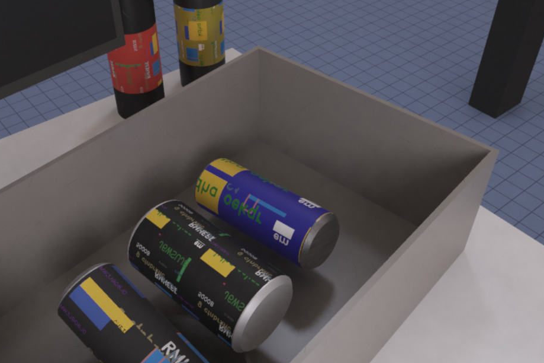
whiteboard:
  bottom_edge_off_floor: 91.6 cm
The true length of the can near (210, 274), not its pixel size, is 13.2 cm.
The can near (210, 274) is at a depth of 41.9 cm.
